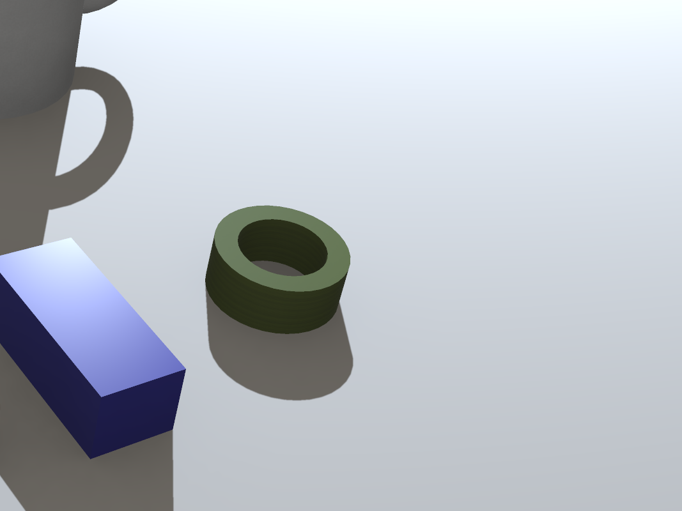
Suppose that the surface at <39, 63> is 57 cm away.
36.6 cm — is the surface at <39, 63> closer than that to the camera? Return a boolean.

false

